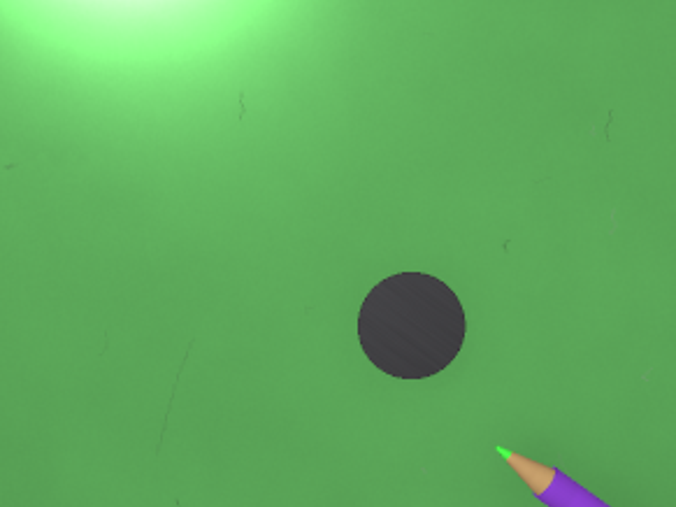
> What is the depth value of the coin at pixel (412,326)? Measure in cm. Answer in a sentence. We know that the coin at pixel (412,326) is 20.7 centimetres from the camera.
In camera coordinates, the coin at pixel (412,326) has a depth of 20.7 cm.
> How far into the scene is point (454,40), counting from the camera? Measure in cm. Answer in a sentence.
Measured from the camera, point (454,40) is 20.4 cm away.
